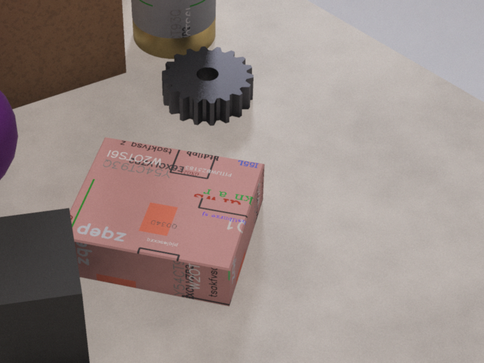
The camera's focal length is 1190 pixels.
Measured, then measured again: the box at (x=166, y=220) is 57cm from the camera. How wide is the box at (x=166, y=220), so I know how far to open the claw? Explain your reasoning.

Depth ≈ 57.0 cm (from the question)
Opposite edges: (74, 201), (251, 236)
Apparent span = √((251 − 74)² + (236 − 201)²) = 180 px
Actual span = depth × apparent span ÷ focal length = 57.0 × 180 ÷ 1190 = 8.6 cm
